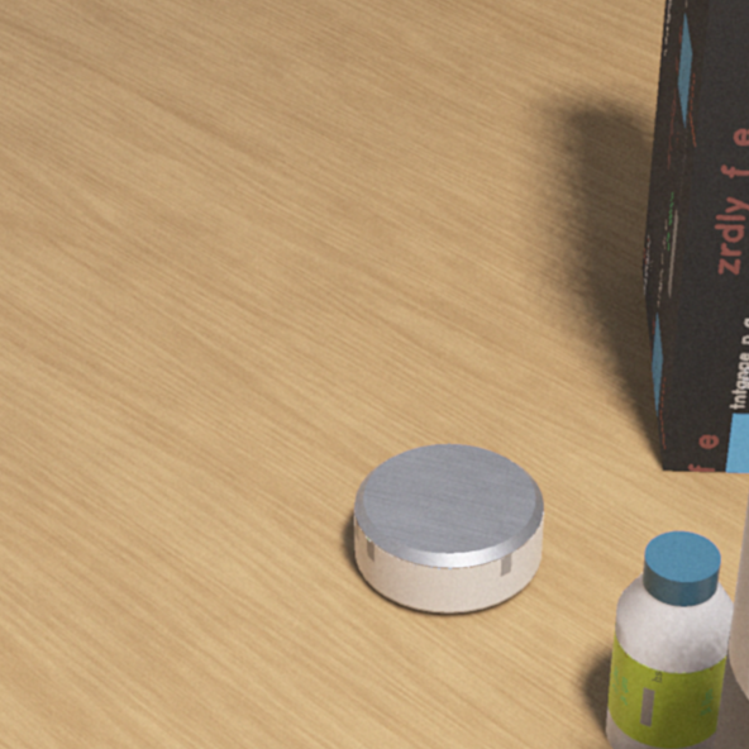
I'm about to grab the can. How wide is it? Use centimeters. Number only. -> 8.2
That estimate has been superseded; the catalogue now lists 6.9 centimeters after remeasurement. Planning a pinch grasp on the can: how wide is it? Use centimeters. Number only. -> 6.9
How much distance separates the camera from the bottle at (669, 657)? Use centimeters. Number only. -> 64
